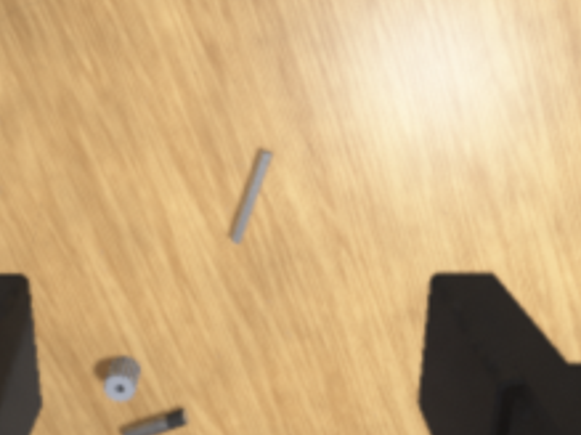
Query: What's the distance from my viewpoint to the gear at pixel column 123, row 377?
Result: The camera is 0.392 m from the gear at pixel column 123, row 377.
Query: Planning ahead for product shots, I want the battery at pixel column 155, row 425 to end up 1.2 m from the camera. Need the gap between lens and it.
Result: 0.422 m from the camera.
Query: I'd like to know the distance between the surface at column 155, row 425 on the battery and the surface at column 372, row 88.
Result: I get 0.257 m.
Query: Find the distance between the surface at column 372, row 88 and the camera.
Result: The surface at column 372, row 88 sits about 0.347 m away.
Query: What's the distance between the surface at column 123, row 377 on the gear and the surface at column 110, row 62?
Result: approx 0.193 m
